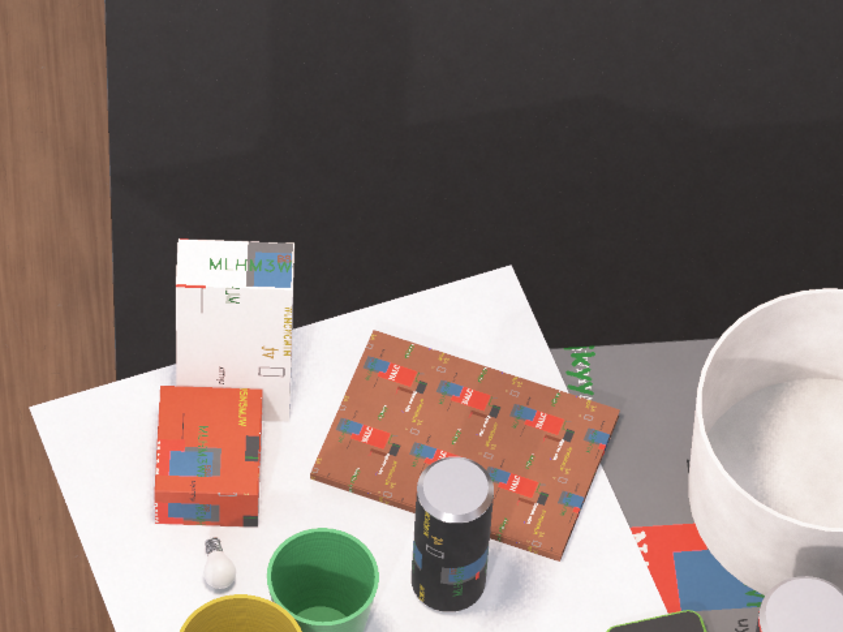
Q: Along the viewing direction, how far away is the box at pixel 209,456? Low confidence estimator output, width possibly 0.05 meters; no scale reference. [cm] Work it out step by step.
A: Physical size ≈ 7.3 cm
Edge pixels: (157, 454), (260, 458)
Apparent size = sqrt((260 - 157)^2 + (458 - 454)^2) = 103 px
Focal length ≈ 5190 px
Depth = focal length * physical size / apparent size = 5190 * 7.3 / 103 = 367.8 cm
